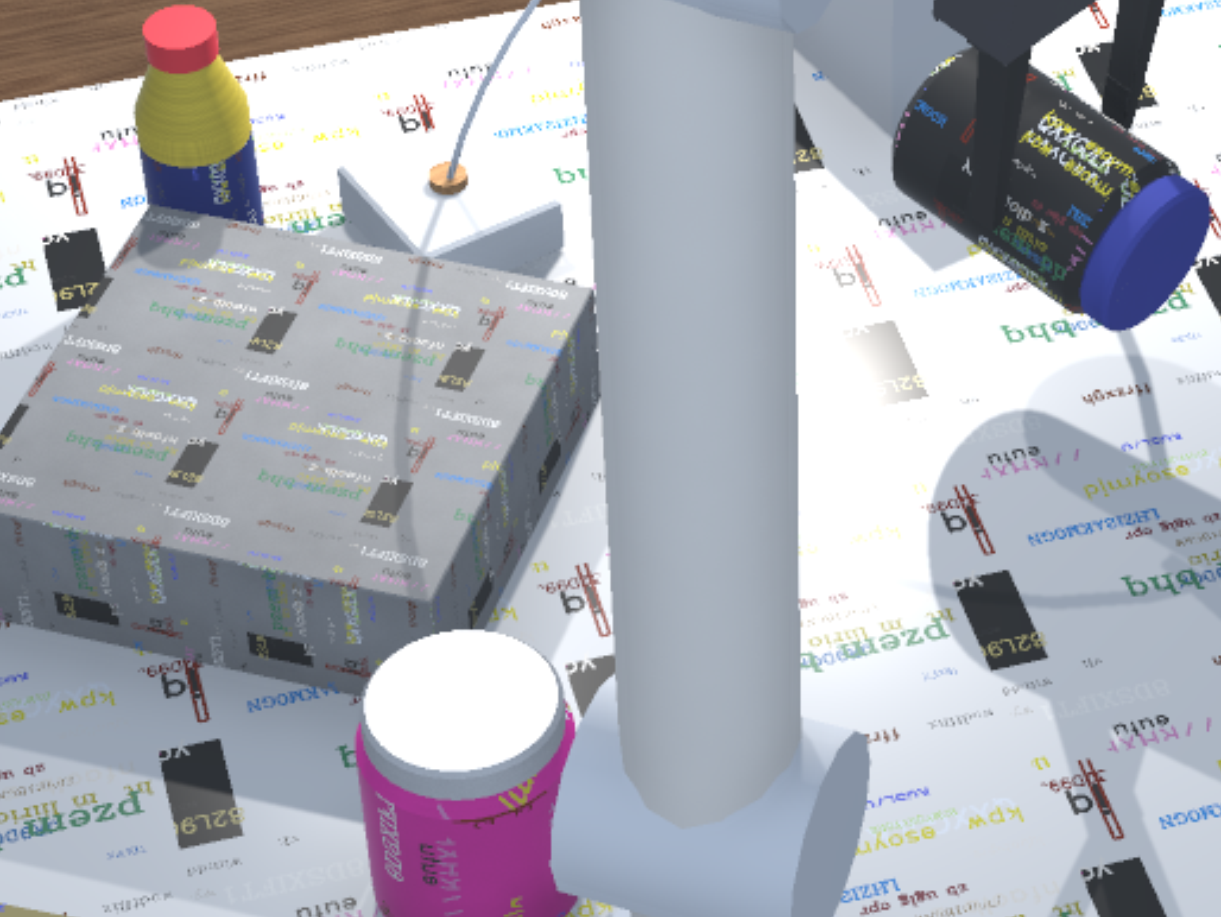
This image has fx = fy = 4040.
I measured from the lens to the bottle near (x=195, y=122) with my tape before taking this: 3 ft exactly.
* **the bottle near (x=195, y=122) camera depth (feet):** 3
